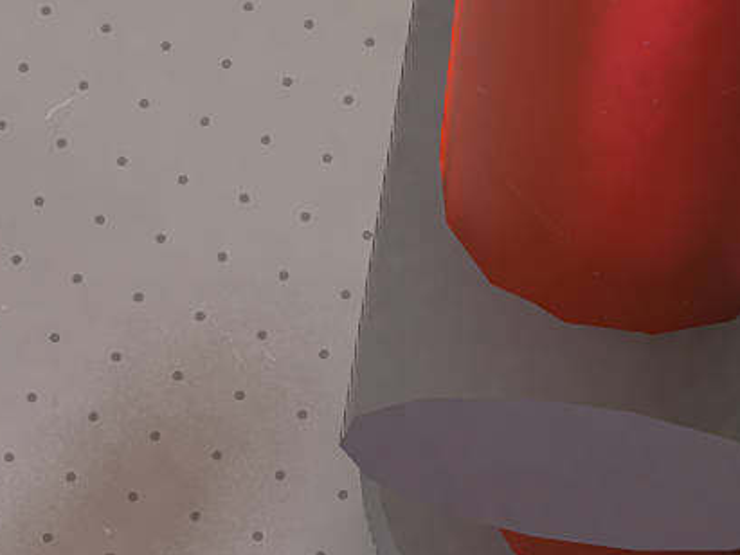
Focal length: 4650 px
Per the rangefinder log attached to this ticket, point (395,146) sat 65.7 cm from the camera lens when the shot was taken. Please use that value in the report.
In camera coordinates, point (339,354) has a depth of 79.1 cm.
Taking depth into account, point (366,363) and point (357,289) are 15.6 cm apart.
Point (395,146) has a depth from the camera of 65.7 cm.
